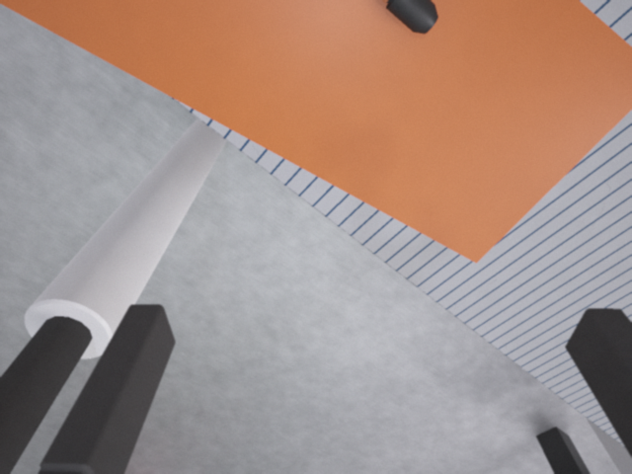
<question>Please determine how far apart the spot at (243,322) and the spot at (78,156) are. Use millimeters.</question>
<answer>Roughly 698 mm.</answer>
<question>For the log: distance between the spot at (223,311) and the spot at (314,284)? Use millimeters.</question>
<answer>I get 325 mm.</answer>
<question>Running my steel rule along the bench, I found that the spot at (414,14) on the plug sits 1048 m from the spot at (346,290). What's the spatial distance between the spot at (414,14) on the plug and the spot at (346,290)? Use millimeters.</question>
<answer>It looks closer to 1048 mm, so I'd double-check that 1048 m.</answer>
